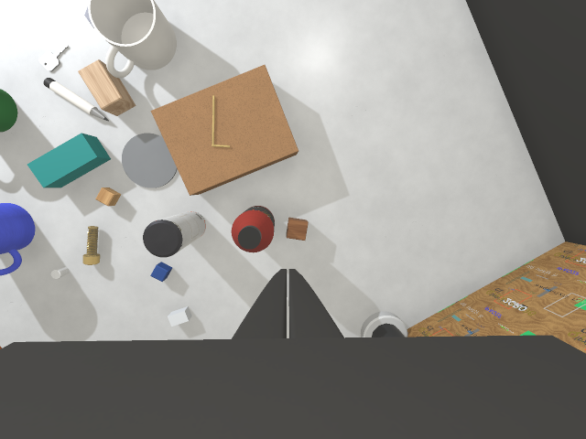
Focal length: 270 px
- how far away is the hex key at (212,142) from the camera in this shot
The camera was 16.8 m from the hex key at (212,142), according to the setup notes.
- Roughly 16.8 inches. The 16.8 m figure must have the wrong number or unit.
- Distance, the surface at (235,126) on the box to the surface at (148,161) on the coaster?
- 7 inches
